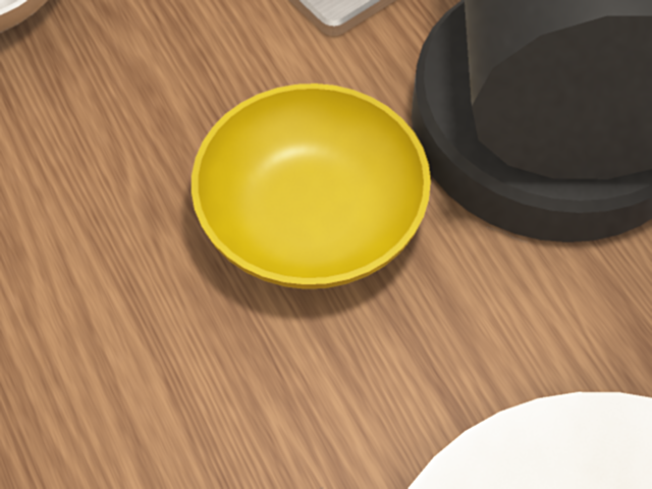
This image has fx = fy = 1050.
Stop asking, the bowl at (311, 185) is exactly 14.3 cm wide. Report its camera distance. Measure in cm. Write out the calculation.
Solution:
Physical span ≈ 14.3 cm (your figure)
Edge pixels: (192, 186), (429, 186)
Span in the image = 429 − 192 = 237 px
Distance = focal length × physical span ÷ span in the image = 1050 × 14.3 ÷ 237 = 63.4 cm
